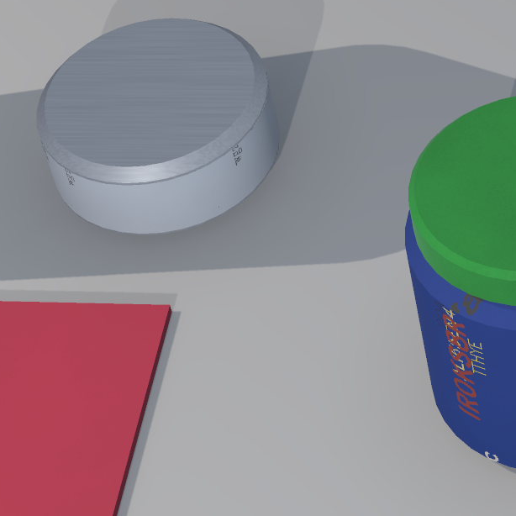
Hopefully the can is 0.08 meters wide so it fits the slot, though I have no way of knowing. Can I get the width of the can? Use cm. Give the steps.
Depth ≈ 77.9 cm
Opposite edges: (48, 161), (271, 91)
Span in pixels = √((271 - 48)² + (161 - 91)²) = 234 px
Focal length ≈ 2190 px
Actual span = depth · span in pixels / focal length = 77.9 · 234 / 2190 = 8.3 cm
